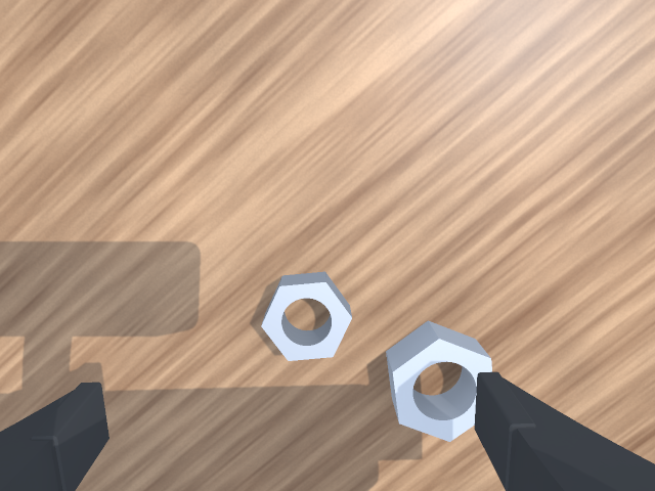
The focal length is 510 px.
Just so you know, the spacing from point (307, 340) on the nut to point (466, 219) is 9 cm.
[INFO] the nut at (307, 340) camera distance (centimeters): 23
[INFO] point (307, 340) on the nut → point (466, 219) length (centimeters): 9
